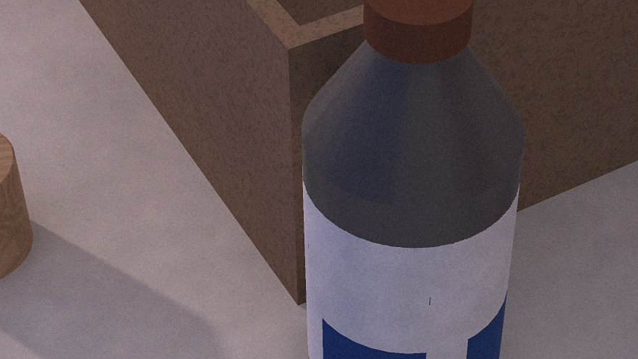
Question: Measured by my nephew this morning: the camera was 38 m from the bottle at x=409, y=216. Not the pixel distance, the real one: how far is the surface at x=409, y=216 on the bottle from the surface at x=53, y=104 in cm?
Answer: around 25.3 centimeters

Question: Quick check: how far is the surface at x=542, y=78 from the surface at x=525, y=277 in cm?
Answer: around 7.6 centimeters

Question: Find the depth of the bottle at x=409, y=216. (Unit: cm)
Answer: I think there's been a mix-up: it looks like 38.4 centimeters, not 38 m.

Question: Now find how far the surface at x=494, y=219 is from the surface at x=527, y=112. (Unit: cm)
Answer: around 11.4 centimeters

